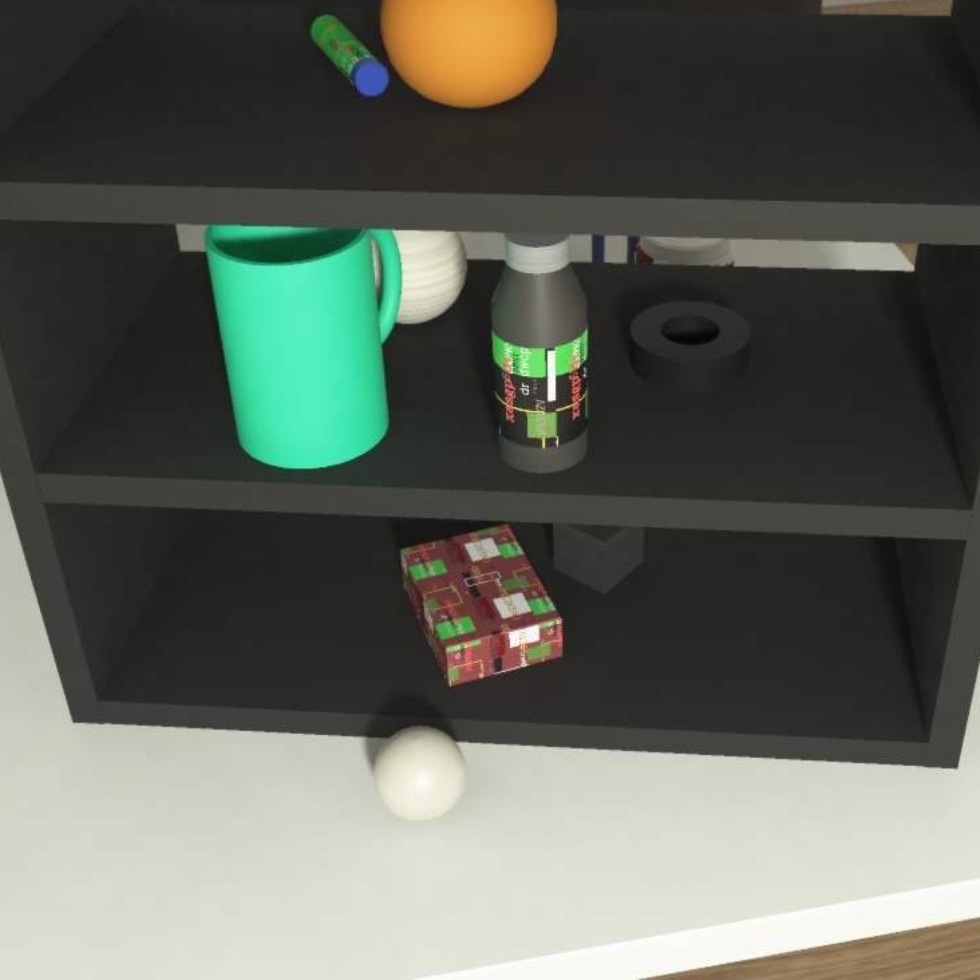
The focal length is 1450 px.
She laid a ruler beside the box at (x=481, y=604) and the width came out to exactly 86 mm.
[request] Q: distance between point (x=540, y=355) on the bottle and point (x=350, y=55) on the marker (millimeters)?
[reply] 208
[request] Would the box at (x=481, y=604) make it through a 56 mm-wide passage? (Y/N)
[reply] N
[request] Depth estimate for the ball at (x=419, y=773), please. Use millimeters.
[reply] 854
